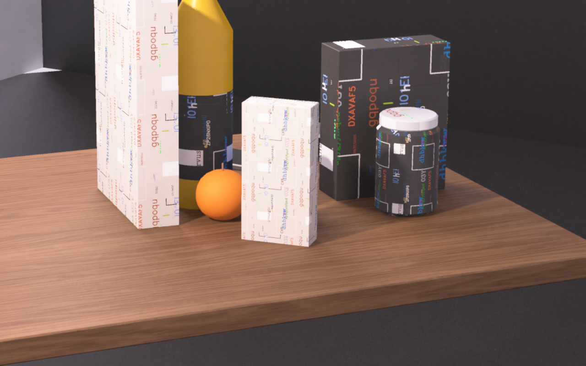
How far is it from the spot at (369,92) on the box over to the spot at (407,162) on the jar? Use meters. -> about 0.12 m
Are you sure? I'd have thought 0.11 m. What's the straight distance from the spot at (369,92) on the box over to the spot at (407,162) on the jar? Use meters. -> about 0.12 m
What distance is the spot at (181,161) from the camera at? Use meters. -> about 2.32 m
